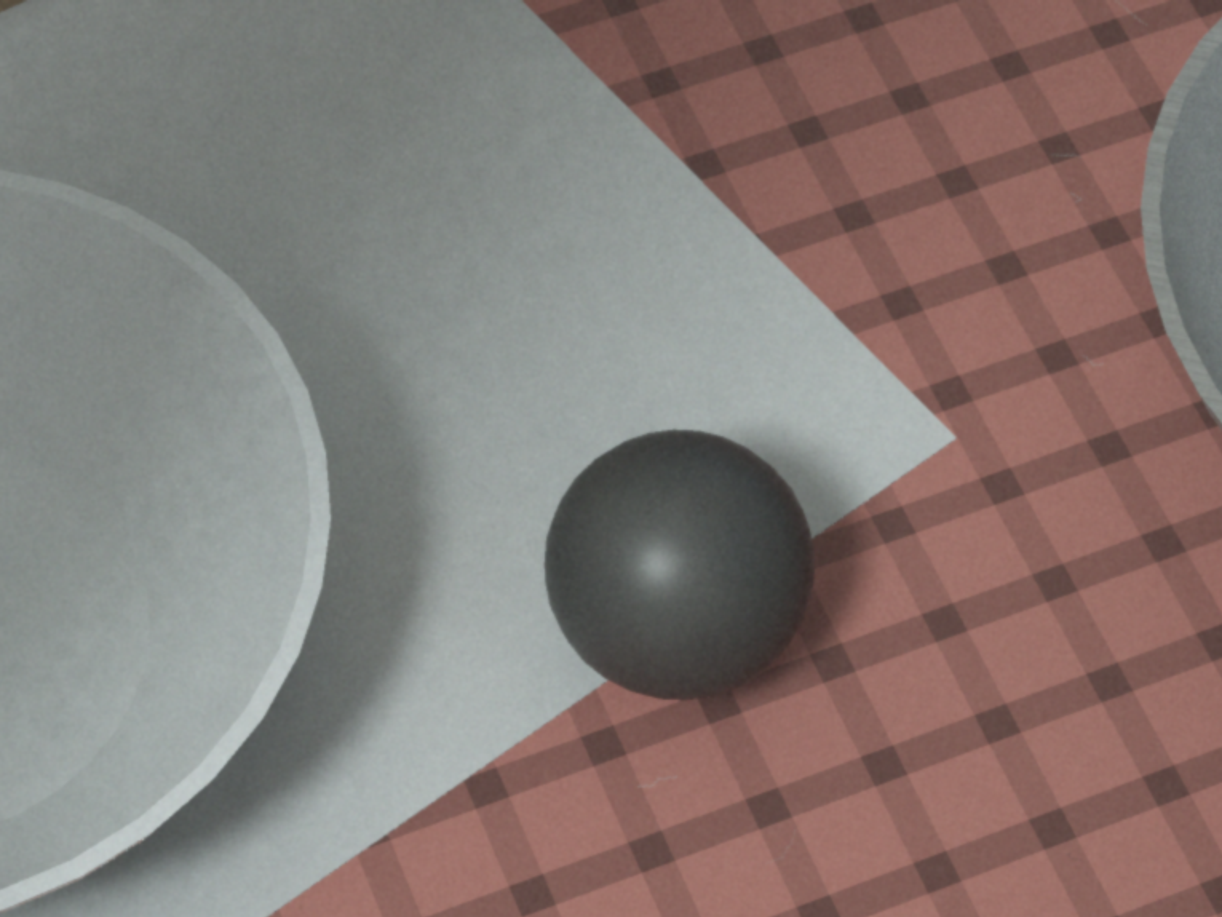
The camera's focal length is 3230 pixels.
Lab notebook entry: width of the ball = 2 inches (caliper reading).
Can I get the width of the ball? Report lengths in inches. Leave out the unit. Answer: 2
